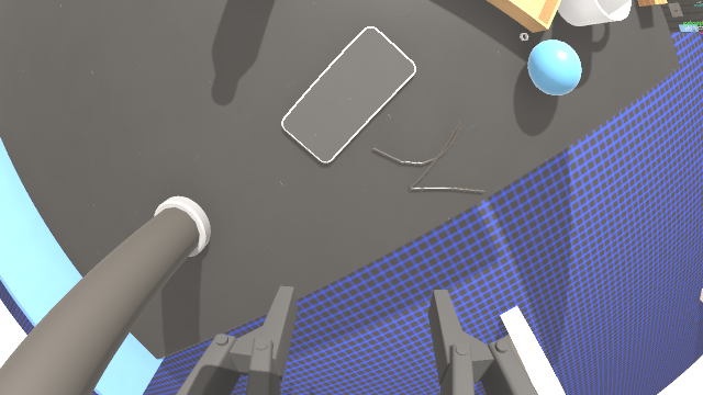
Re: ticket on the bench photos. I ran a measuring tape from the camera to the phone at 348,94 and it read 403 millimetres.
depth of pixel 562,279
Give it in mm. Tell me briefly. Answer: 1634 millimetres from the camera.
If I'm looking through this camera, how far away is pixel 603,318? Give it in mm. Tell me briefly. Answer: That's 1764 millimetres.
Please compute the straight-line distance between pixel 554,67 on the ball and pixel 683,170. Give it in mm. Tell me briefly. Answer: 2257 millimetres
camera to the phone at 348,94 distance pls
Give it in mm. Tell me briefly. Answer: 403 millimetres from the camera.
